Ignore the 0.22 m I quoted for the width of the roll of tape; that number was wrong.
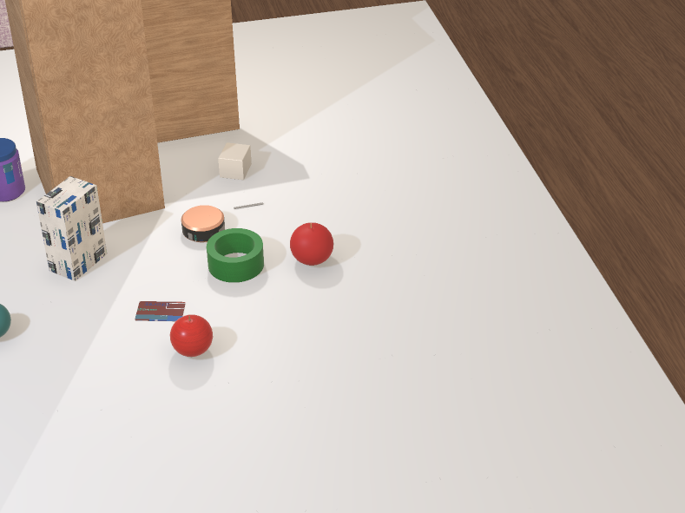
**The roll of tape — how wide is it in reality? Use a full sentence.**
In reality, the roll of tape is 0.1 m wide.

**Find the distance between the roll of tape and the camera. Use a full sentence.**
Measured from the camera, the roll of tape is 2.31 m away.

